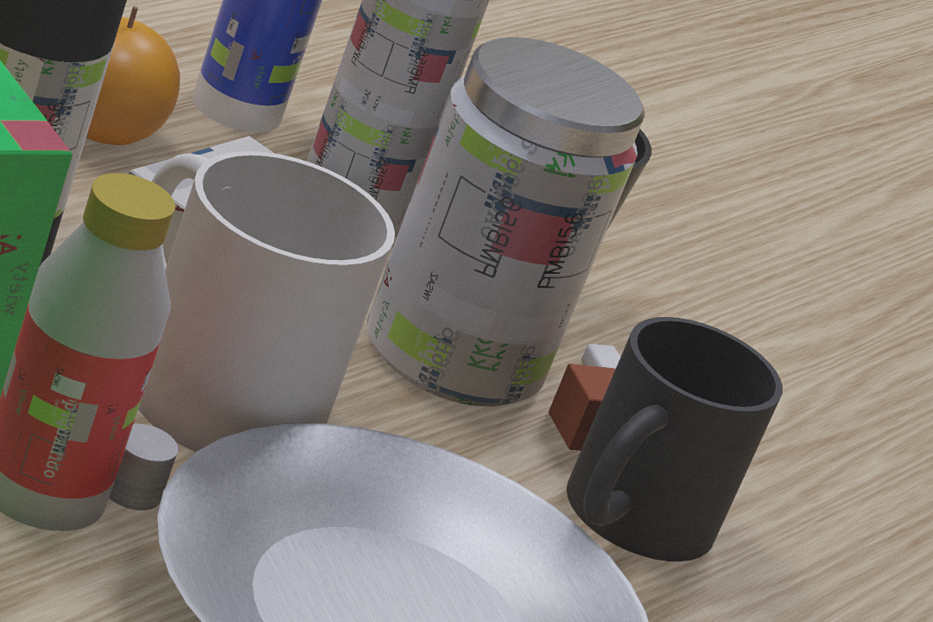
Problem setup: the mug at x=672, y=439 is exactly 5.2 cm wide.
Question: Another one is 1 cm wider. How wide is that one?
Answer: It works out to 6.2 cm.

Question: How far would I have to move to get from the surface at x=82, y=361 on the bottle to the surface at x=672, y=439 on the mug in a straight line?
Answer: Between the surface at x=82, y=361 on the bottle and the surface at x=672, y=439 on the mug, the distance is 20.7 cm.

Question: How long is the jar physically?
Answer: The longest visible dimension of the jar is 12.7 cm.

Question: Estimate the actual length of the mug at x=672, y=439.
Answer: The span of the mug at x=672, y=439 along its longest direction is 8.1 cm.

